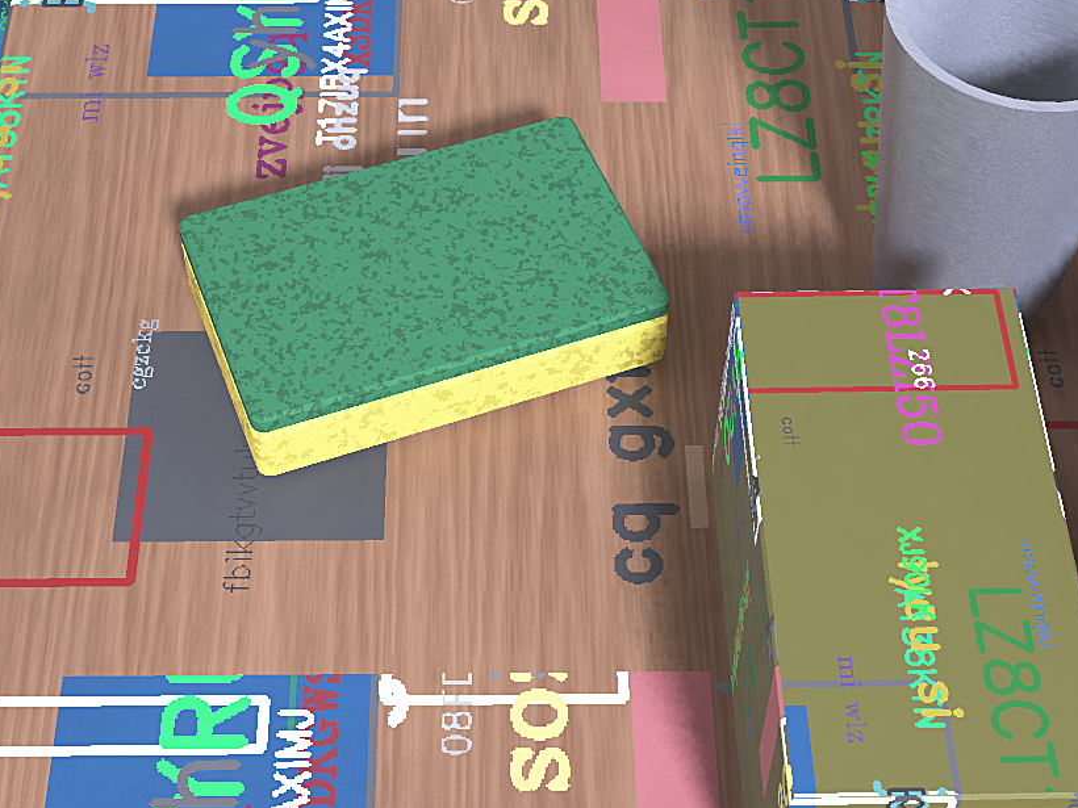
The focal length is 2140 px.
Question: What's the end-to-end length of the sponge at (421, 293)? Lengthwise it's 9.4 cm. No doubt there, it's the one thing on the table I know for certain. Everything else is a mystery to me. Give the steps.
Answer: Physical span ≈ 9.4 cm (as stated)
No estimate is needed, so the answer is 9.4 cm.
